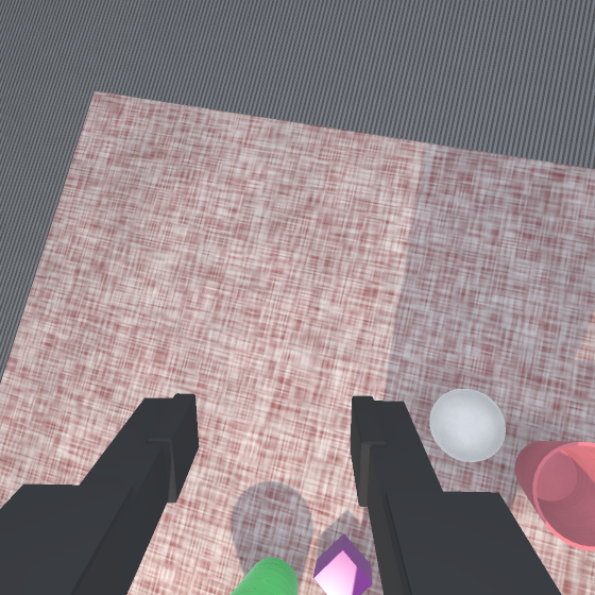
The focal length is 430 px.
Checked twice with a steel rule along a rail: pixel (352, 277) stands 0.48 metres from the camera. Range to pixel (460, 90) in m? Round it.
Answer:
around 1.49 metres
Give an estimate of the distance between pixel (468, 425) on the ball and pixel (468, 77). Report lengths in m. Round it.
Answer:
around 1.49 metres
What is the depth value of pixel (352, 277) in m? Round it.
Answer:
0.48 metres
